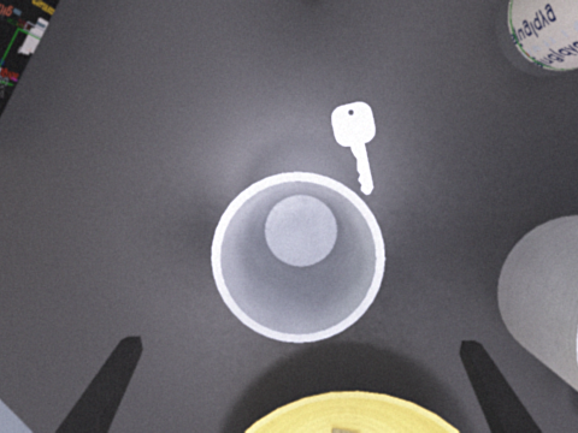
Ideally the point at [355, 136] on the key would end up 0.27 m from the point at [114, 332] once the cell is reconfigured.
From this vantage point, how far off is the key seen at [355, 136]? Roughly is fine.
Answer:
Approx. 0.24 m
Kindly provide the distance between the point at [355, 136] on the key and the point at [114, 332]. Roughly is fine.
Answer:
Approx. 0.18 m
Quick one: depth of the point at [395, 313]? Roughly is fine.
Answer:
Approx. 0.26 m
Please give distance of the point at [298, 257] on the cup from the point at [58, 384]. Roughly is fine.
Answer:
Approx. 0.17 m
